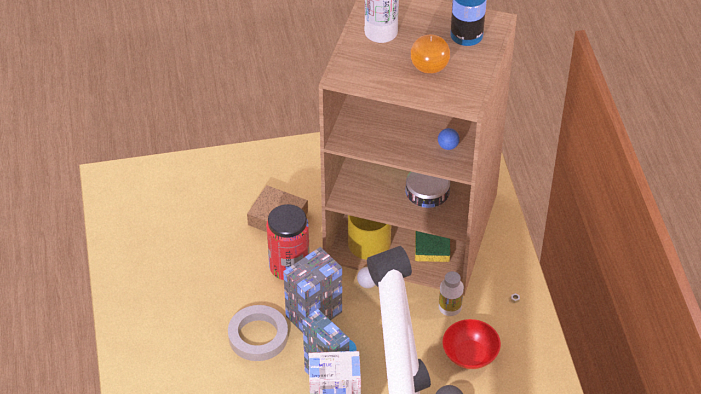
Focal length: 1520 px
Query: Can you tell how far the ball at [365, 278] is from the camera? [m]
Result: 2.96 m
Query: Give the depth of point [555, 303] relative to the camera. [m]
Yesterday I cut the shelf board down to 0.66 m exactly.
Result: 3.7 m
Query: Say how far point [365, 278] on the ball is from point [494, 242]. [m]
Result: 0.29 m
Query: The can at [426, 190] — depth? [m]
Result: 2.89 m
